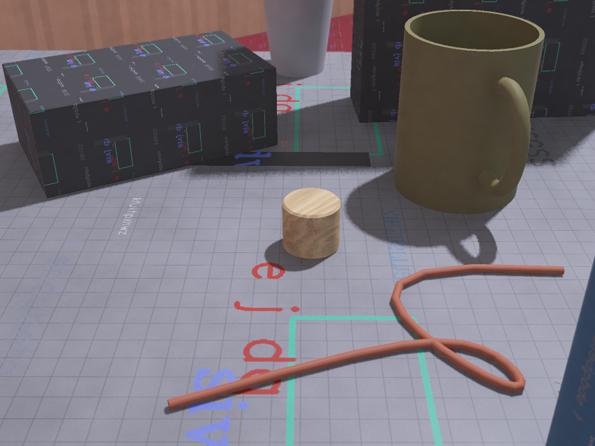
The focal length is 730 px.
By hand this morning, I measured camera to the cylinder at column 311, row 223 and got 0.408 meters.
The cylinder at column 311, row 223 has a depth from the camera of 0.408 meters.
